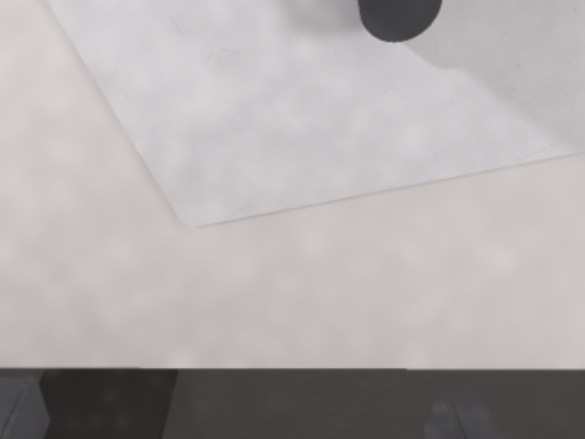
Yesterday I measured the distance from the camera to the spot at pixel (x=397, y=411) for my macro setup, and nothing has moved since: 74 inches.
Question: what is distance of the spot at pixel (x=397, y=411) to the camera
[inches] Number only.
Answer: 74

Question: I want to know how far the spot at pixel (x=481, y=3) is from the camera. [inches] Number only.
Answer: 8.8

